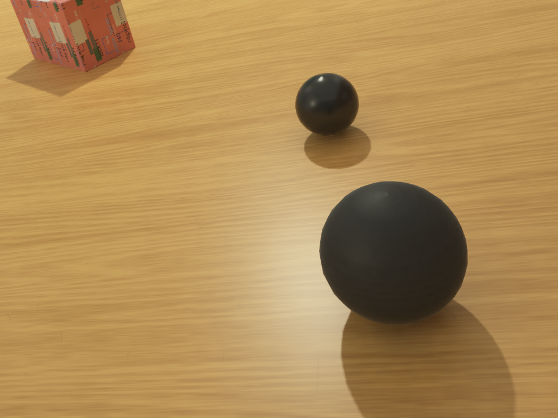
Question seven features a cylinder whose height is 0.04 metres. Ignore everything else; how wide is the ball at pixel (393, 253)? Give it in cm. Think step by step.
Distance: about 22.8 cm
Endpoints: (341, 200), (446, 305)
Apparent size = sqrt((446 - 341)^2 + (305 - 200)^2) = 148 px
Focal length: about 600 px
Physical size = distance * apparent size / focal length = 22.8 * 148 / 600 = 5.6 cm
